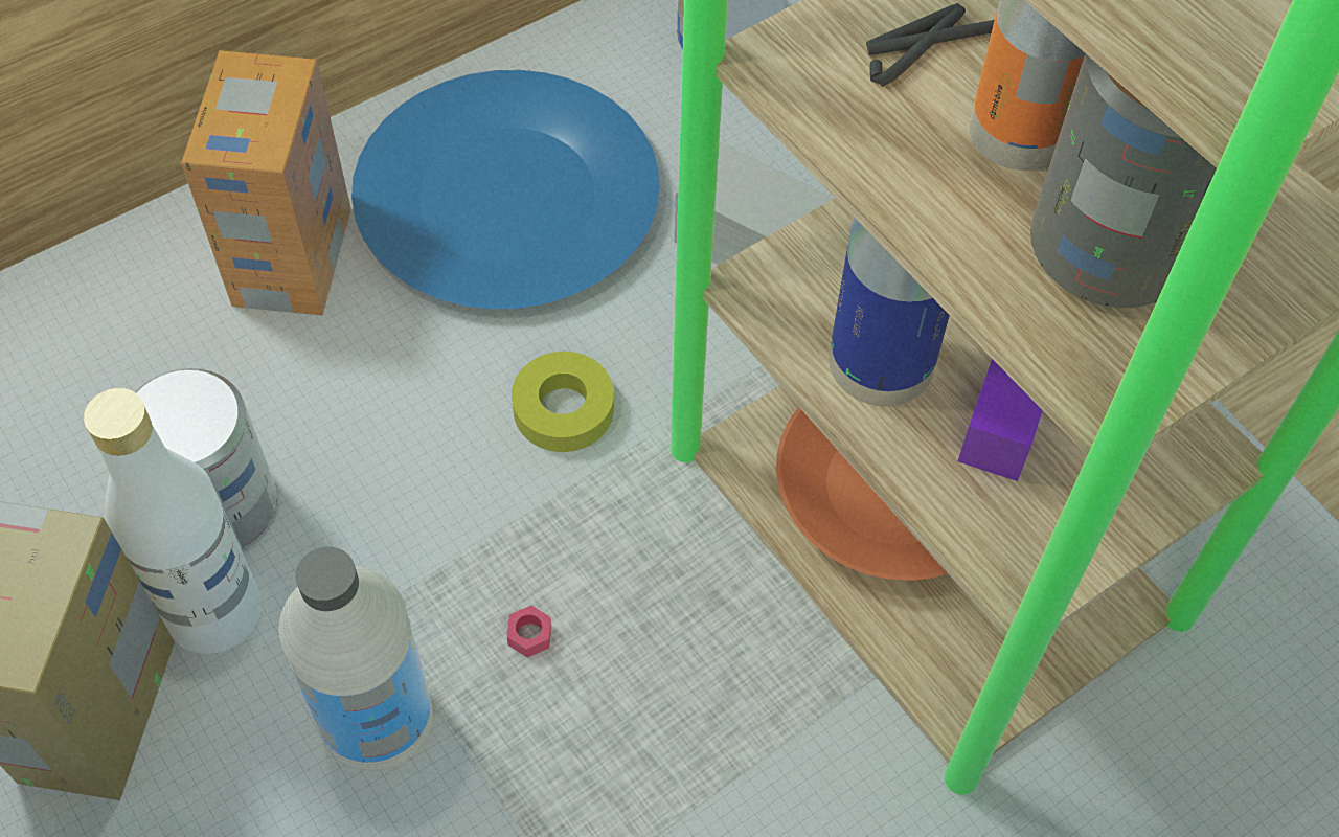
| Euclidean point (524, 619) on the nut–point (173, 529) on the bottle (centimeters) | 23 |
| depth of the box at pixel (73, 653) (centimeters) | 88 |
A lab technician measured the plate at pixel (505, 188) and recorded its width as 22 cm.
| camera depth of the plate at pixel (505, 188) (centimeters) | 122 |
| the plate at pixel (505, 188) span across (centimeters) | 22 |
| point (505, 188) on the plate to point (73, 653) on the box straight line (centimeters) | 49 |
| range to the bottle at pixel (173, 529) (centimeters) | 91 |
